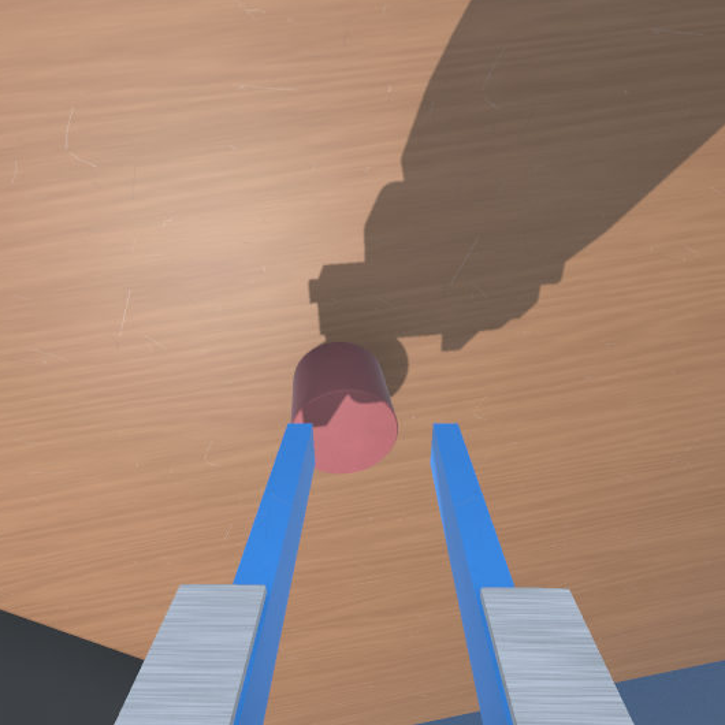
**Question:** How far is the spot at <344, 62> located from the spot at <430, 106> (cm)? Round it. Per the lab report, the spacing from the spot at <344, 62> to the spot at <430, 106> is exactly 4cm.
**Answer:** 4cm.

